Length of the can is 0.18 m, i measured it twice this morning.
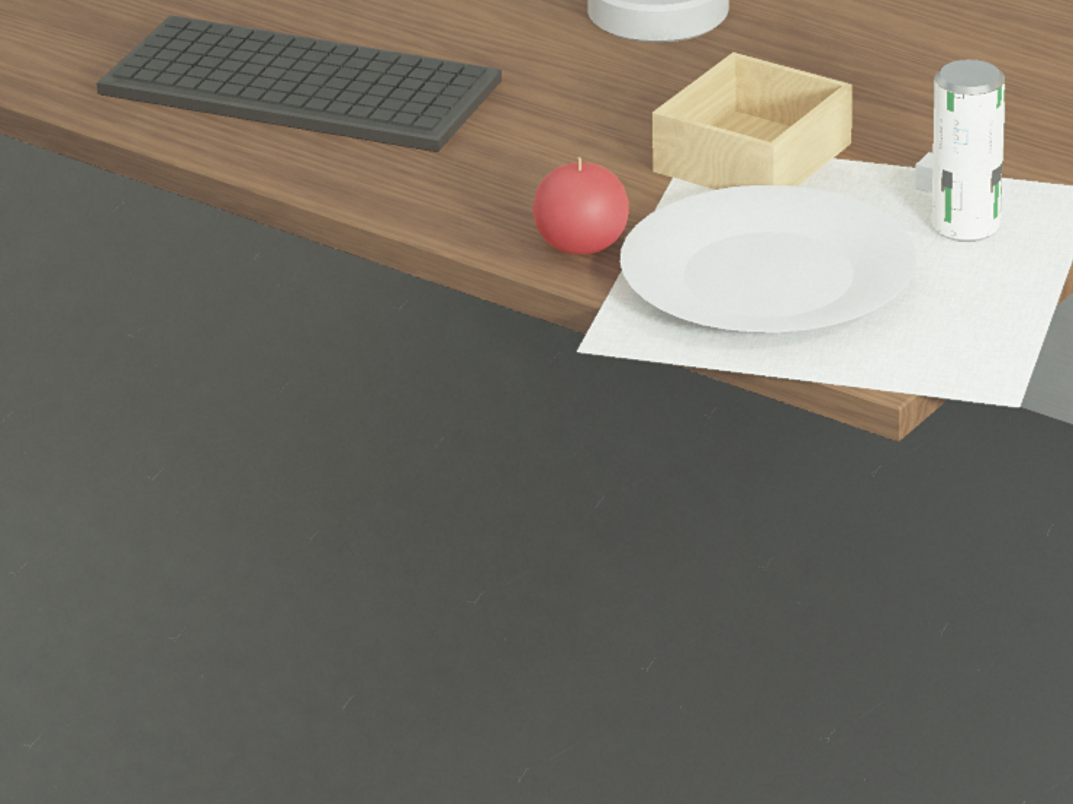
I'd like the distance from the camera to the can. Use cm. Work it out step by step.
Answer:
Actual span = 18.0 cm (given)
Opposite edges: (966, 241), (970, 60)
Span in the image = sqrt((970 - 966)^2 + (241 - 60)^2) = 181 px
Focal length ≈ 4080 px
Depth = focal length * actual span / span in the image = 4080 * 18.0 / 181 = 405.7 cm
